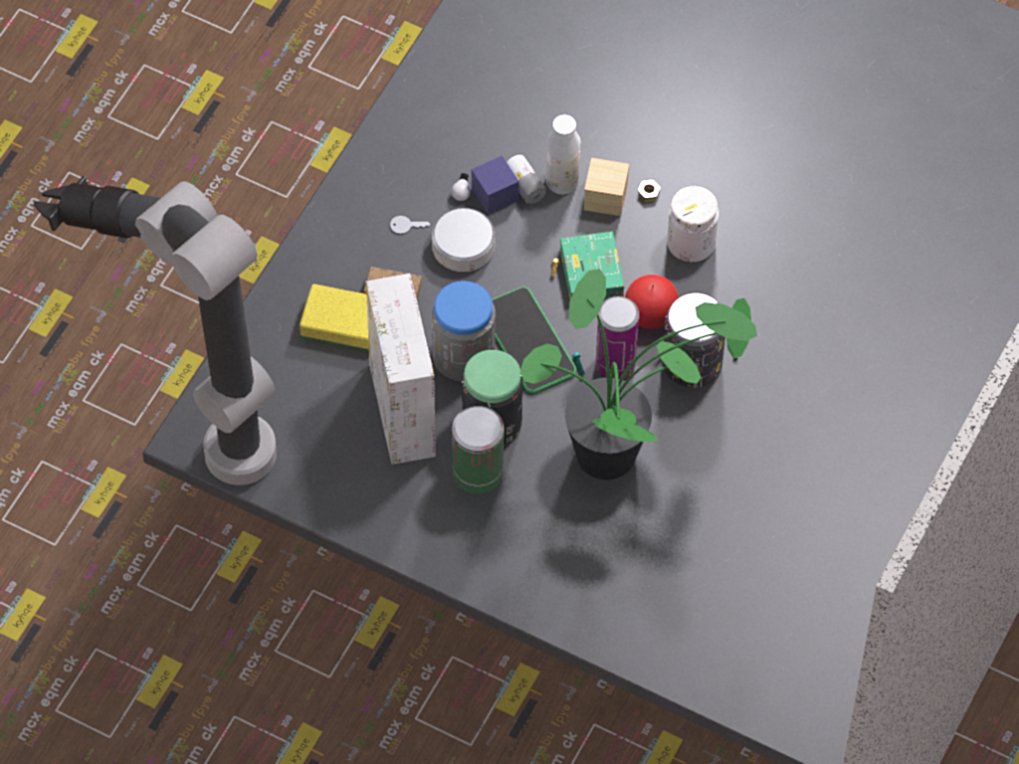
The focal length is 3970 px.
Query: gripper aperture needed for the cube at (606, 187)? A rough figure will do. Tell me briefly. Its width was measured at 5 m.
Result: 5 m can't be right. It looks like about 5 centimetres.
